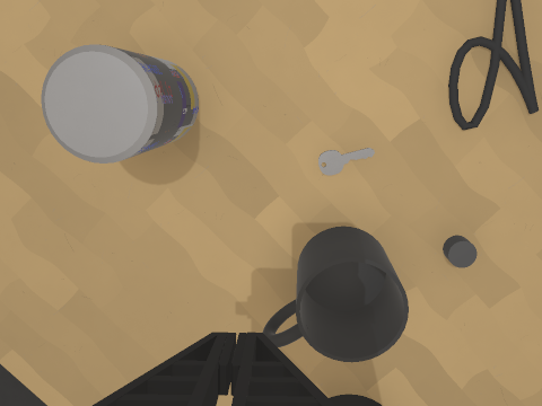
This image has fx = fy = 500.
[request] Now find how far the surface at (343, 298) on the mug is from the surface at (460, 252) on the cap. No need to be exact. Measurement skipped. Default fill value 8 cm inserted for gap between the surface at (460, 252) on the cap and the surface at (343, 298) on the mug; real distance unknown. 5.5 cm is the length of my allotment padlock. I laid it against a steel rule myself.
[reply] It comes to 10 cm.
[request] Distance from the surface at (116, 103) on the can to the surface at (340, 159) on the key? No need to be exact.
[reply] I'd say 18 cm.
